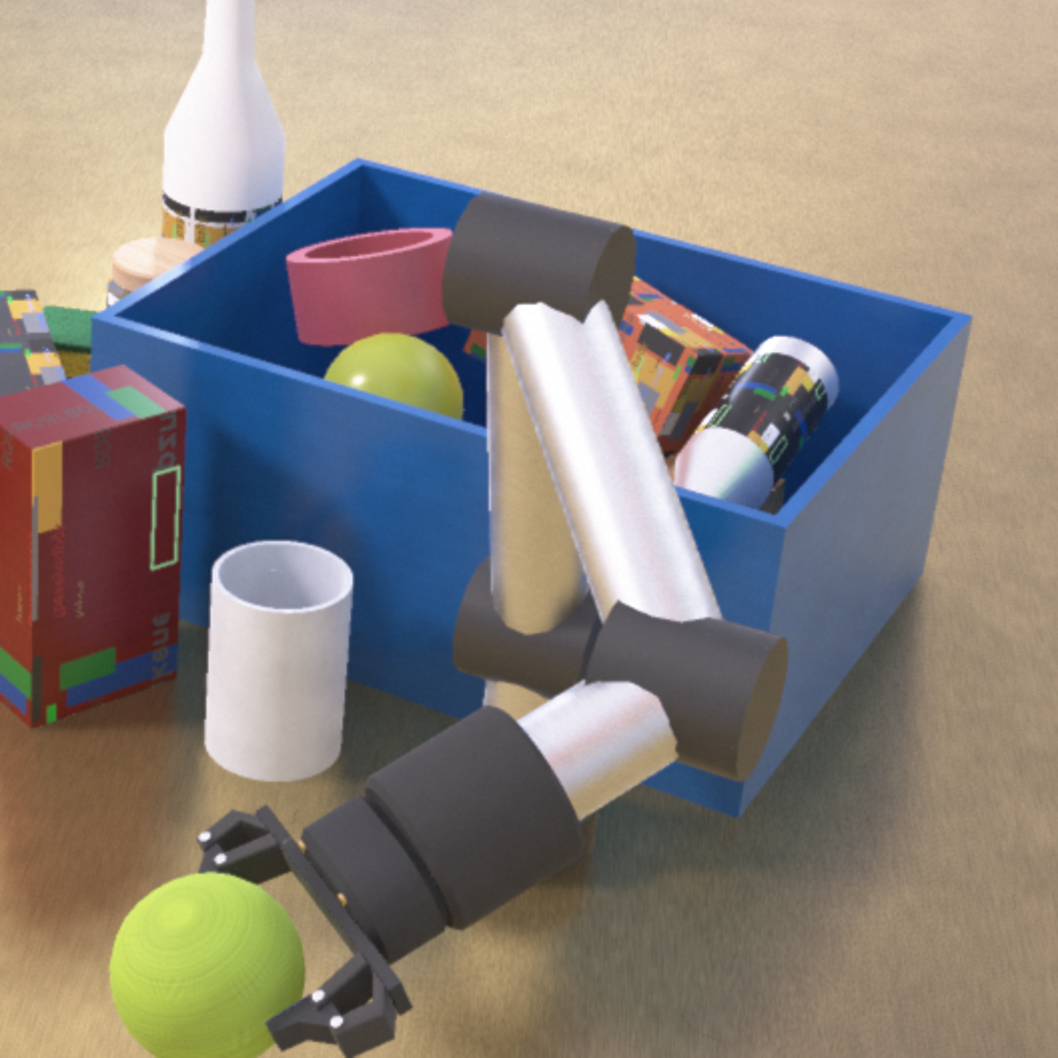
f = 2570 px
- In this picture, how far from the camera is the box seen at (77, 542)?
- 1.31 metres
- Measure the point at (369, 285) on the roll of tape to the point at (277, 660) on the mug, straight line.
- 0.26 metres
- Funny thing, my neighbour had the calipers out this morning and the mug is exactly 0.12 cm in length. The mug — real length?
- I think there's been a mix-up: it looks like 0.12 metres, not 0.12 cm.
